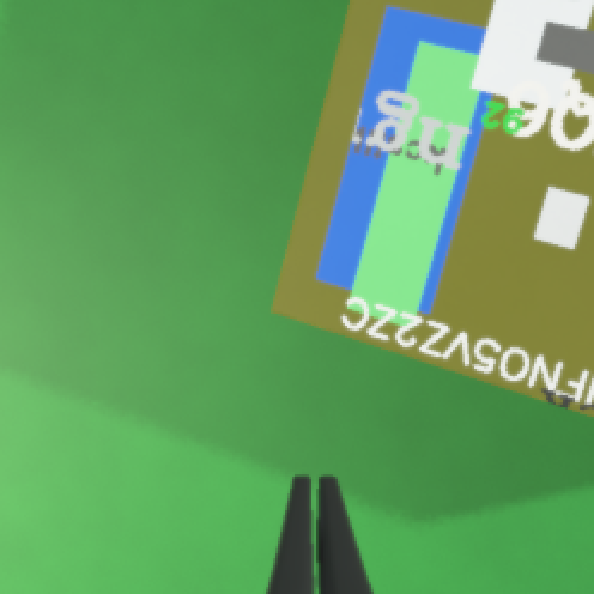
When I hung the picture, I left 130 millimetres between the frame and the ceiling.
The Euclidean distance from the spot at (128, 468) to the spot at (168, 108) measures 122 millimetres.
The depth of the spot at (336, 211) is 153 millimetres.
